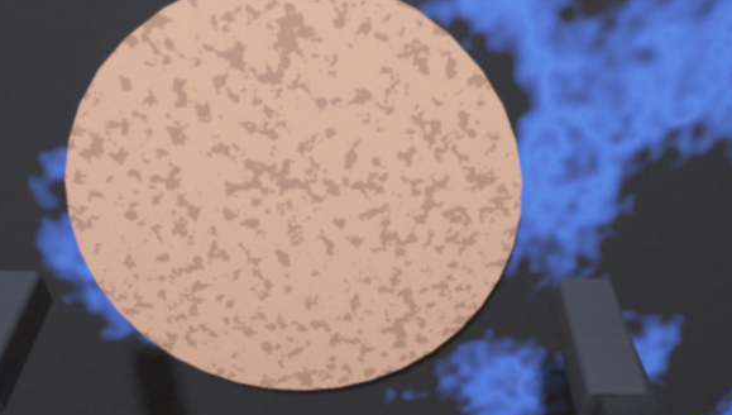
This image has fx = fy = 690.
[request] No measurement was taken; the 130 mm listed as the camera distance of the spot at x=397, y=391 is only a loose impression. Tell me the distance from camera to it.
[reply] 171 mm
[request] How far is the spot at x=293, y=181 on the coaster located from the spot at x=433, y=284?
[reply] 39 mm
